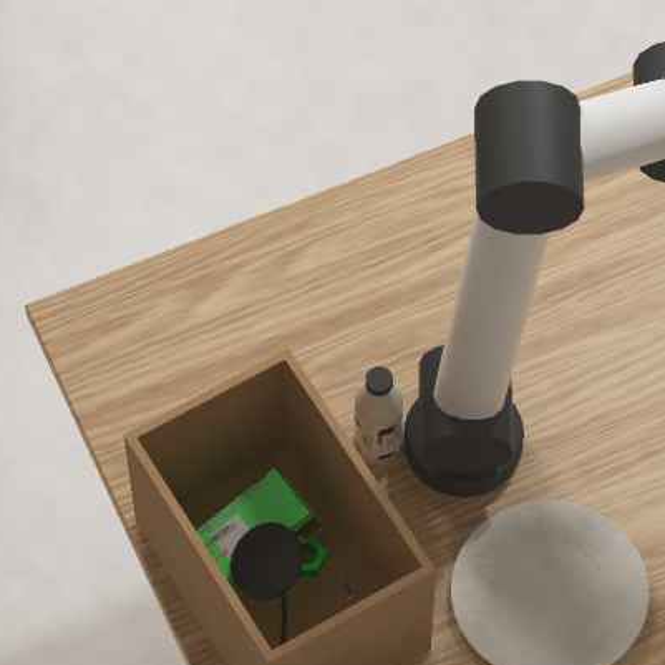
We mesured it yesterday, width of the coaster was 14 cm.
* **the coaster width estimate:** 14 cm
